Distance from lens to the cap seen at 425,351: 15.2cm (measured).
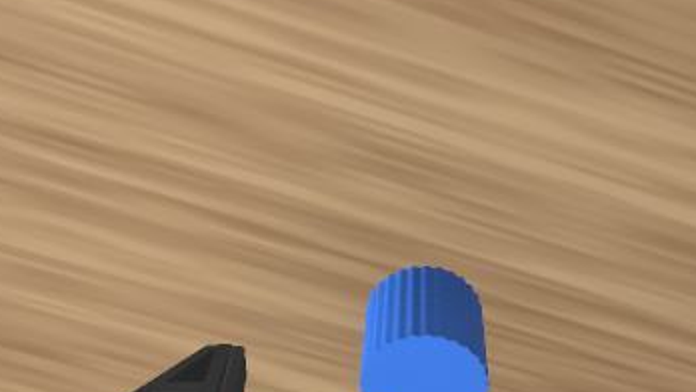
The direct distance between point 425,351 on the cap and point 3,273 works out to 8.3cm.
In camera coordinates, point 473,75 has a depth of 14.9cm.
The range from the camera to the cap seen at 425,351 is 15.2cm.
